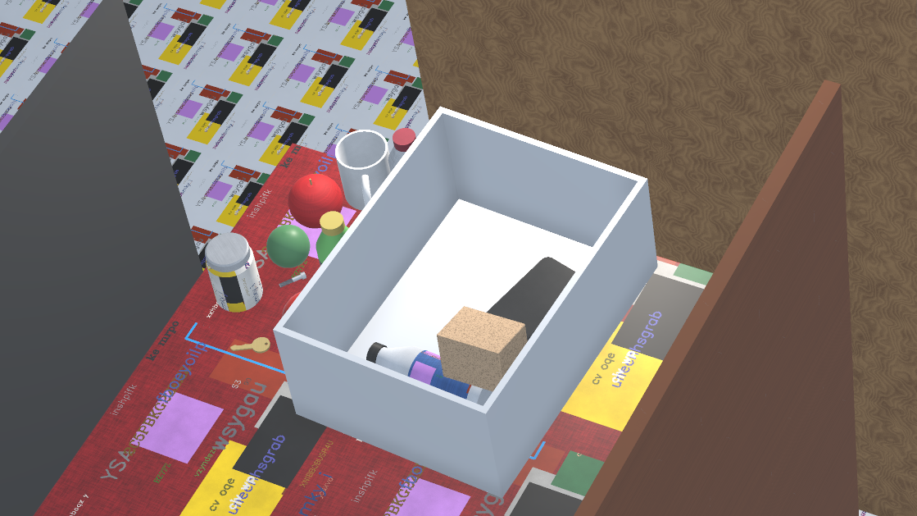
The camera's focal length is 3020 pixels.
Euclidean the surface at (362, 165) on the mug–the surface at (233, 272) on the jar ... 0.28 m
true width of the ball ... 0.06 m
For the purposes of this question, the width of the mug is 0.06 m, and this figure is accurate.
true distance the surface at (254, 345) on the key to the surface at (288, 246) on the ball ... 0.13 m
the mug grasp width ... 0.06 m
